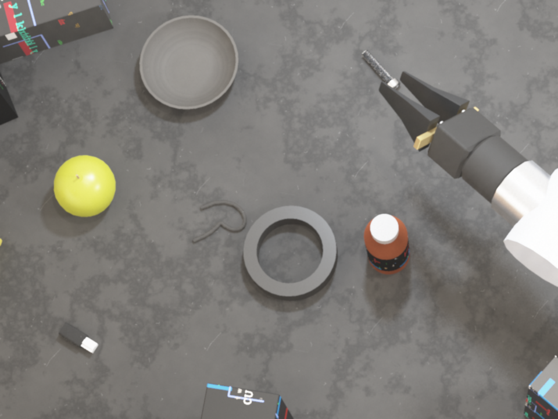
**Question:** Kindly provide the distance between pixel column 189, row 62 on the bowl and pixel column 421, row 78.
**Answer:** 0.28 metres

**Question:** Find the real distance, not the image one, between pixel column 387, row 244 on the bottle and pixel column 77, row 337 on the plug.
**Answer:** 0.38 metres

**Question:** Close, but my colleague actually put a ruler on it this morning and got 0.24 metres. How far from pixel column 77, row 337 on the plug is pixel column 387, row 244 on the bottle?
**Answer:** 0.24 metres

